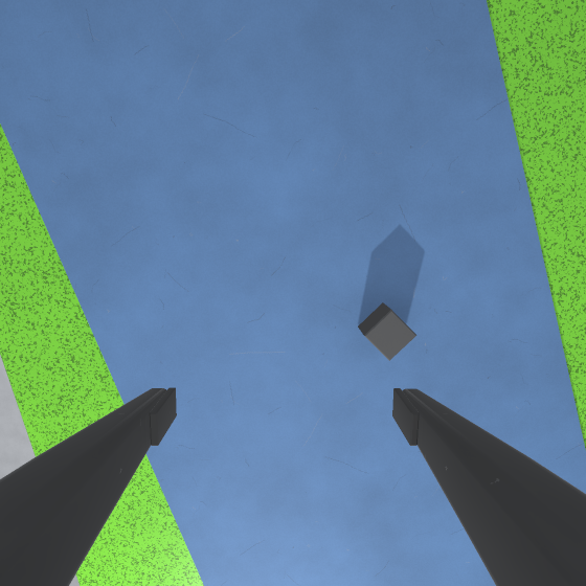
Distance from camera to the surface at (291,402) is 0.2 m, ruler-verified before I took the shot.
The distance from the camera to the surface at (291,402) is 0.2 m.
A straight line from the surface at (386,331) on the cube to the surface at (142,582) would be 0.2 m long.
